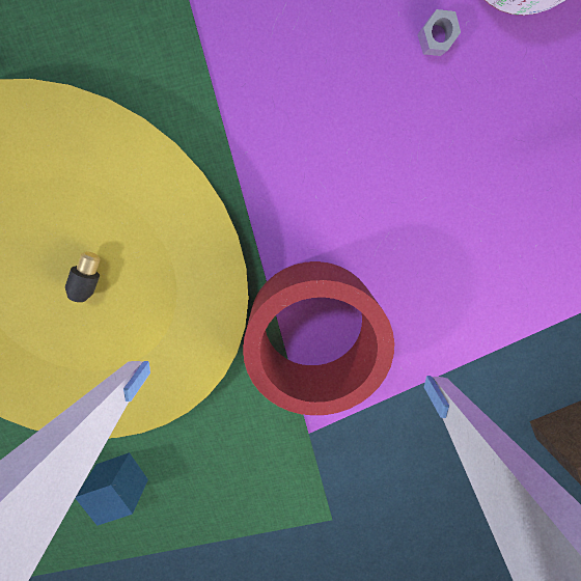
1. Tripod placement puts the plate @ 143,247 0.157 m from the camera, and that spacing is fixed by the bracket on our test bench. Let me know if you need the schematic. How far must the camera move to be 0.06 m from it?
0.097 m
